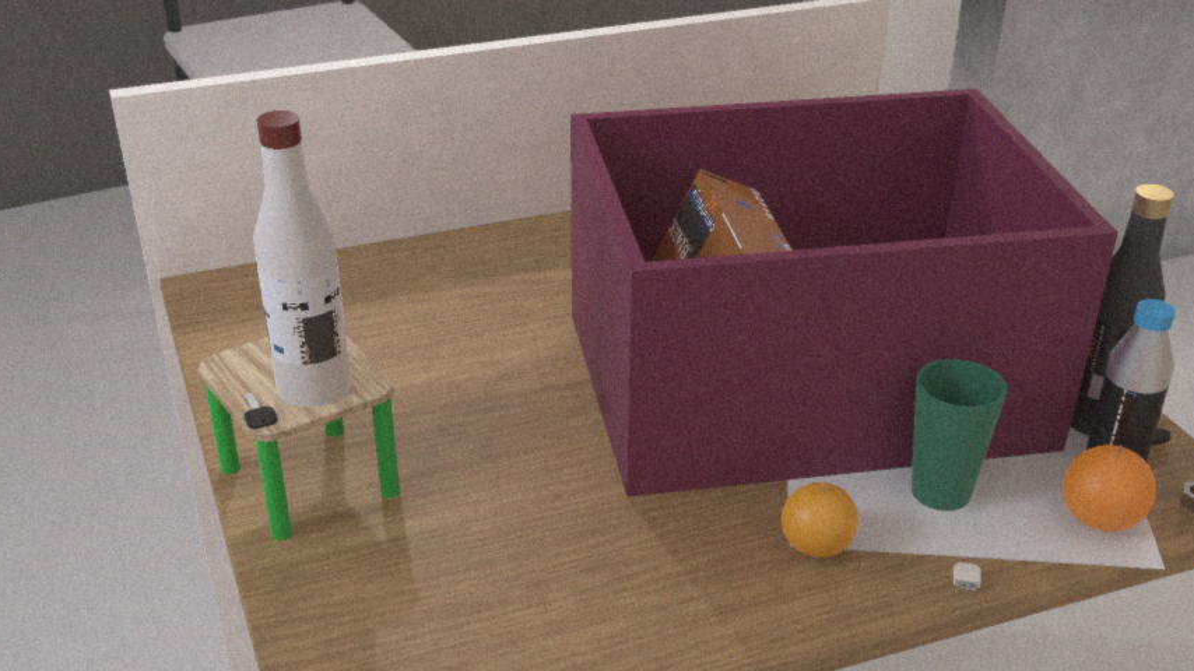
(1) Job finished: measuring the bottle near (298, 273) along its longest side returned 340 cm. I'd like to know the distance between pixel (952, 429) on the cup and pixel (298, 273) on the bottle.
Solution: 53 cm
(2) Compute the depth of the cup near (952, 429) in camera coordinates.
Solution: 115.5 cm
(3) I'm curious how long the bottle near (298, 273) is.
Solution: 340 cm can't be right. It looks like about 23.5 cm.
